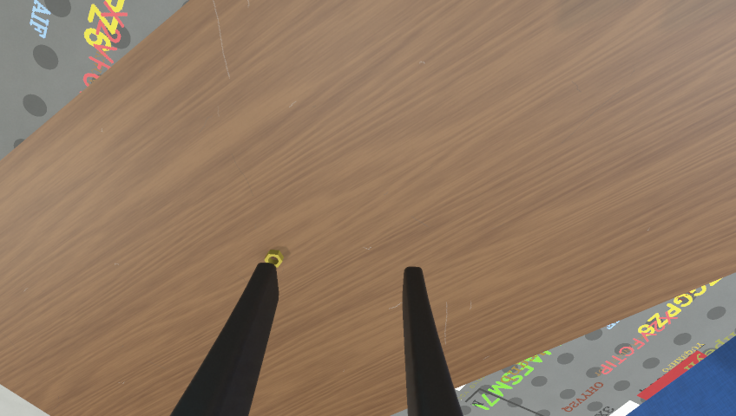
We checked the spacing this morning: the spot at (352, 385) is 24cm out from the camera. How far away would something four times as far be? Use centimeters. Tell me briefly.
That would be 96cm.

